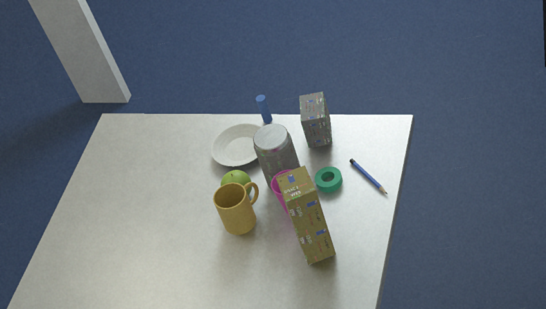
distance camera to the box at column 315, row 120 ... 7 feet
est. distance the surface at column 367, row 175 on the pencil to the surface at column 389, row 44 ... 5 feet
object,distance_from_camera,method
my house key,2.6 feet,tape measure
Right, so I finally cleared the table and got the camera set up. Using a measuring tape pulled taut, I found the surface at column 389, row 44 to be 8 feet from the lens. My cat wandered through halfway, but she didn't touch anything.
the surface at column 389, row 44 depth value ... 8 feet
